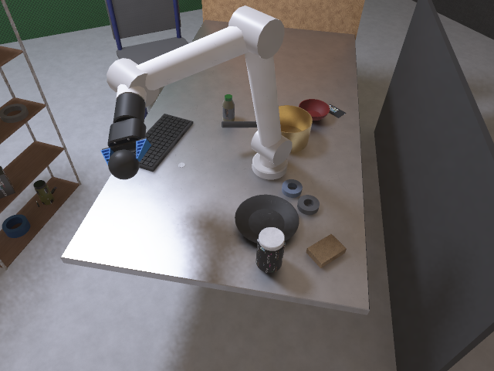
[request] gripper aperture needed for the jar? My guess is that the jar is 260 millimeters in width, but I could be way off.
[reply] approximately 68 millimeters
